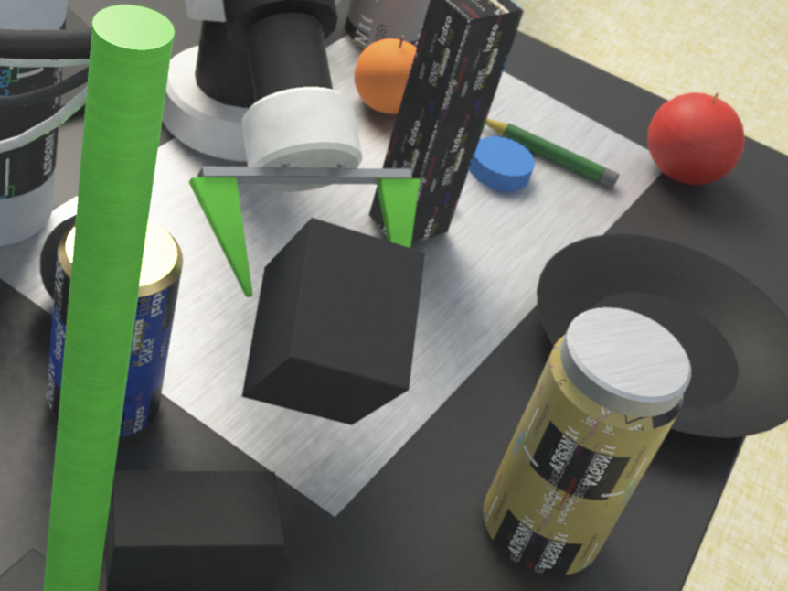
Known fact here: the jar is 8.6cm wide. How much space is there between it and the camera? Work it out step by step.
Actual span ≈ 8.6 cm, as given
Endpoints: (526, 408), (642, 474)
Span in the image = √((642 - 526)² + (474 - 408)²) = 133 px
Focal length ≈ 1260 px
Depth = focal length × actual span / span in the image = 1260 × 8.6 / 133 = 81.5 cm
